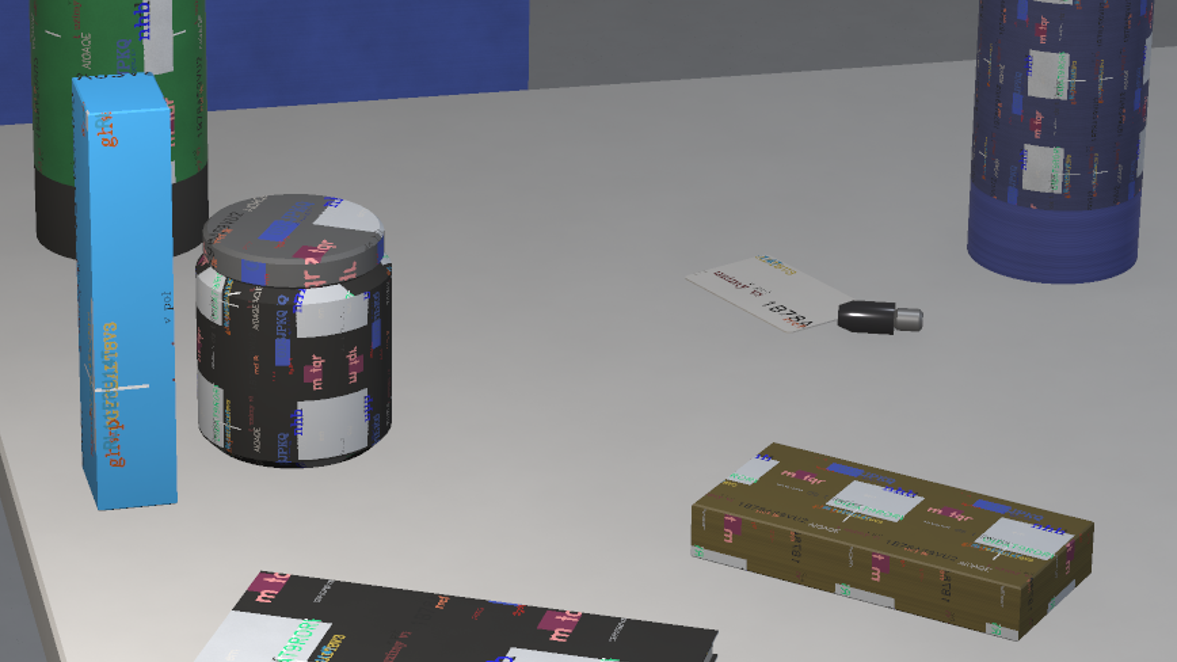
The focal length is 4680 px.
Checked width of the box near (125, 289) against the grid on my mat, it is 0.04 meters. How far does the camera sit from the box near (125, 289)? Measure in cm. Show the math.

Real size ≈ 4.0 cm (as stated)
Opposite edges: (77, 292), (172, 290)
Apparent size = sqrt((172 - 77)^2 + (292 - 290)^2) = 95 px
Depth = focal length * real size / apparent size = 4680 * 4.0 / 95 = 197.1 cm
